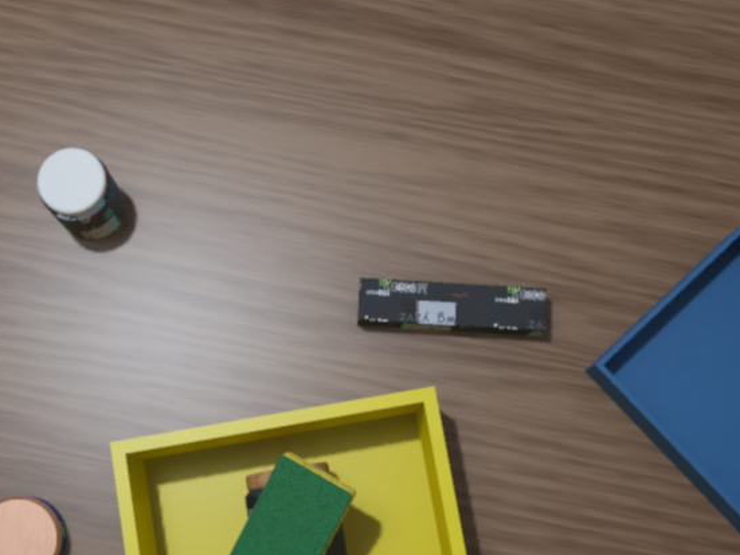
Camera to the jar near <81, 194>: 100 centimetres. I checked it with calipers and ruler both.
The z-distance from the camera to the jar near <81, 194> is 100 centimetres.
